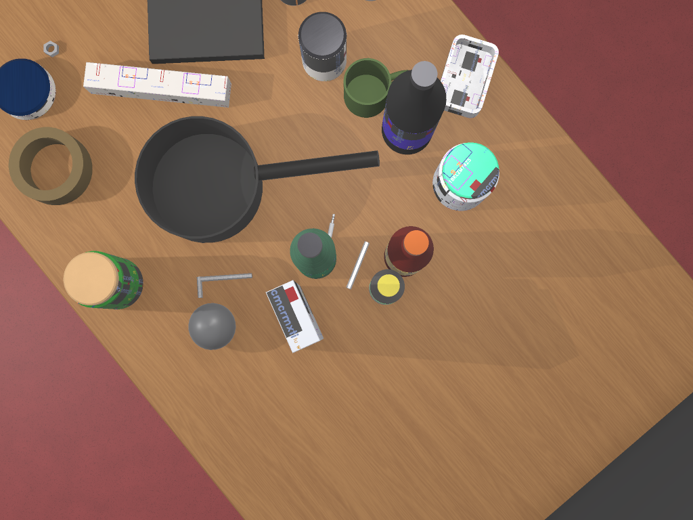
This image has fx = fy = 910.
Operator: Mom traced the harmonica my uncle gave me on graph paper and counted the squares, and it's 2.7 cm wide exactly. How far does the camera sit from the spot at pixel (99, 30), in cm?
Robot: 136.3 cm
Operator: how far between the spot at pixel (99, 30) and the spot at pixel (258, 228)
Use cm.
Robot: 38.1 cm
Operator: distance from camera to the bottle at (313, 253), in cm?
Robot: 110.8 cm
